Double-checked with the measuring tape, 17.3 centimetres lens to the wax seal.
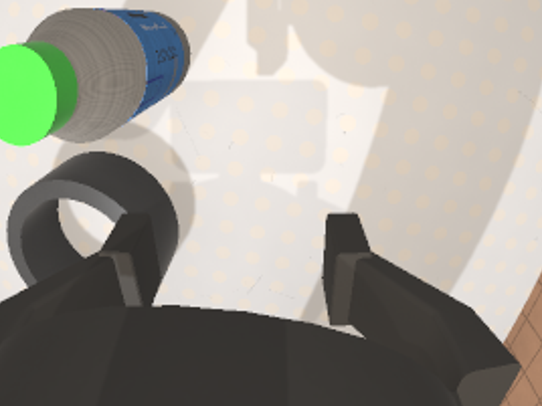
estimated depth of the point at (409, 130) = 22.4 centimetres
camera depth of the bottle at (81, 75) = 11.5 centimetres
